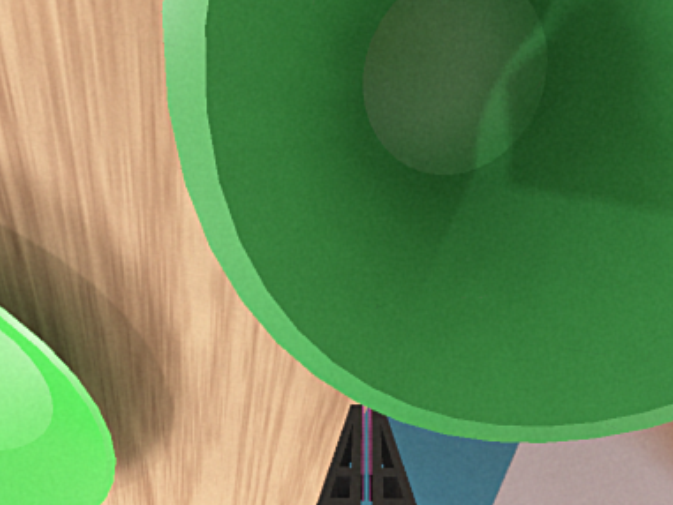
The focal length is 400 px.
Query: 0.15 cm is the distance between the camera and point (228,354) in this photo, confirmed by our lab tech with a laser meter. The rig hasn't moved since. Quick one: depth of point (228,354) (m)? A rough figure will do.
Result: I think there's been a mix-up: it looks like 0.15 metres, not 0.15 cm.
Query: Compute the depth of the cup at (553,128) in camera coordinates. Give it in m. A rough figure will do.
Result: 0.09 metres
